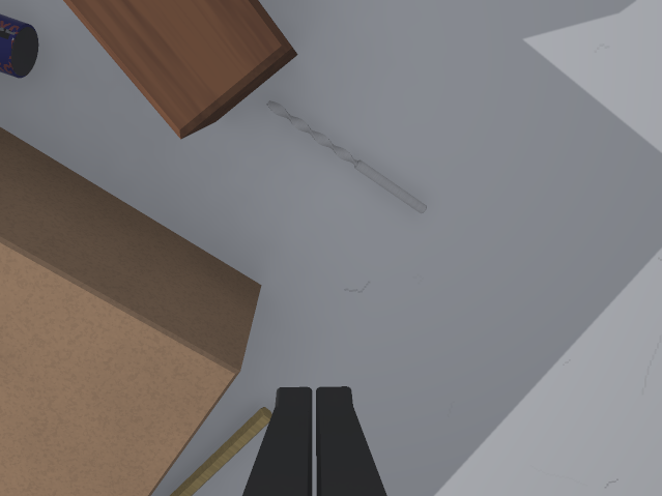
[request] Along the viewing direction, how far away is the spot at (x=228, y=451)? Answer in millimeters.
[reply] Roughly 183 mm.
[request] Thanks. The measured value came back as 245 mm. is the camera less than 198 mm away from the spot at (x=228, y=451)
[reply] No.
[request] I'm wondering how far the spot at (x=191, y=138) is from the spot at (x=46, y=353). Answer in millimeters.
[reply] Roughly 95 mm.
